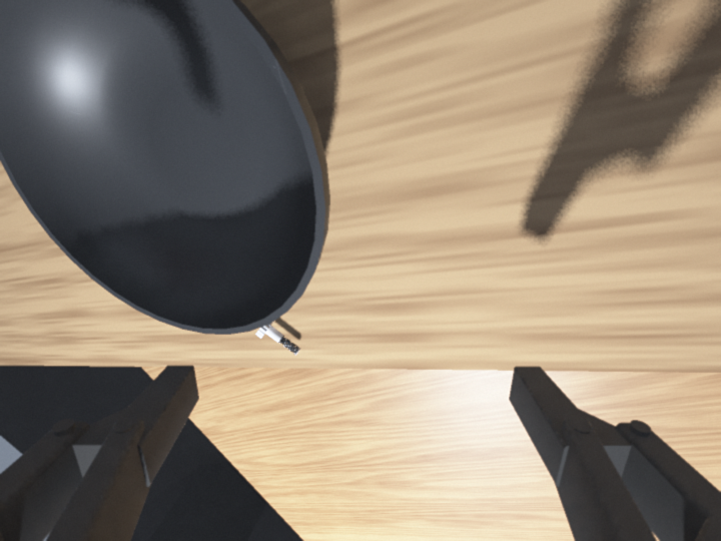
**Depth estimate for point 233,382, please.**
Looks like 10.2 inches.

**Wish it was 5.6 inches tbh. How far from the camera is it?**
Close to 10.2 inches.

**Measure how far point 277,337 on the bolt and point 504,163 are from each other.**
Around 5.4 inches.

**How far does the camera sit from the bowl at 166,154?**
6.9 inches from the camera.

